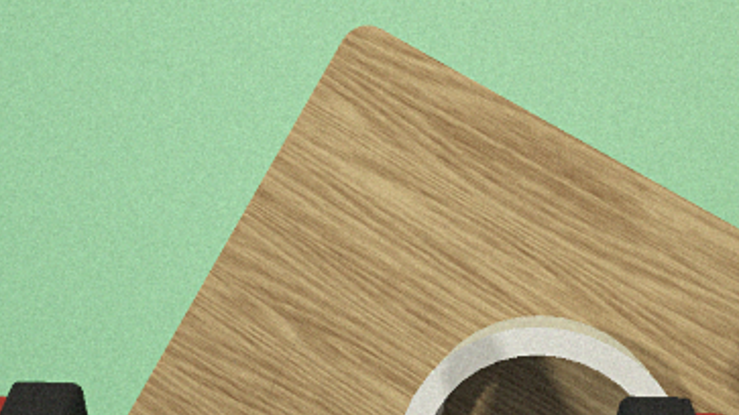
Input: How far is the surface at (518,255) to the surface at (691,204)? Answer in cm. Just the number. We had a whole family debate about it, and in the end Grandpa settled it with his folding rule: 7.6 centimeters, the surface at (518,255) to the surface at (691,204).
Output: 7.6
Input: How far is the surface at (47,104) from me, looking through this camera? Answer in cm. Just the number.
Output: 45.2
